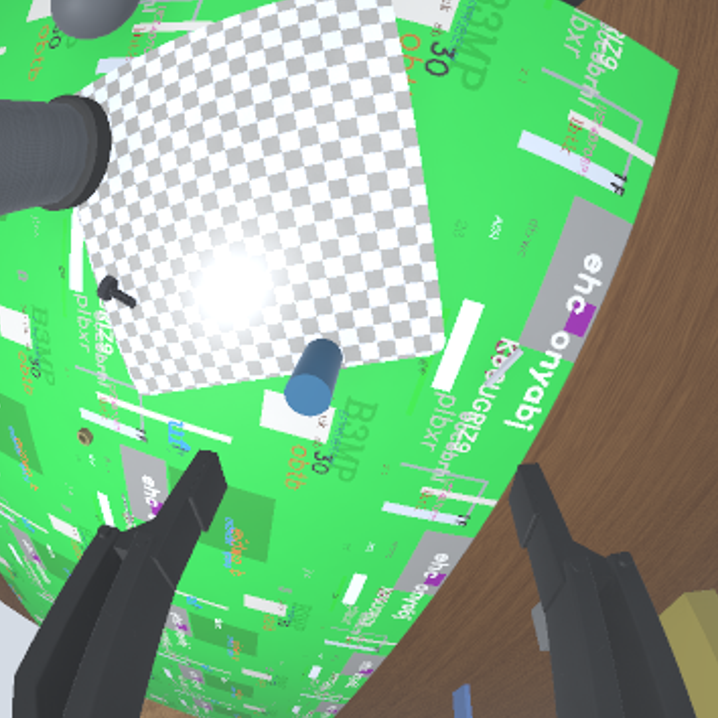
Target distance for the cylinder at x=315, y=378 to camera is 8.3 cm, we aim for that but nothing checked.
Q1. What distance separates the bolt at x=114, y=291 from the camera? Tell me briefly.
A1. Maybe 26 cm.

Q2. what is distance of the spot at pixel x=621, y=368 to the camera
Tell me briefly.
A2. The spot at pixel x=621, y=368 sits about 101 cm away.

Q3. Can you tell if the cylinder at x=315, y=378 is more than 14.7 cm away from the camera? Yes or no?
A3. yes

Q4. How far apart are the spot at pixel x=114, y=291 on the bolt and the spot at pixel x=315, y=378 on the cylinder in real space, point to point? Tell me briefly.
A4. ~17.4 cm

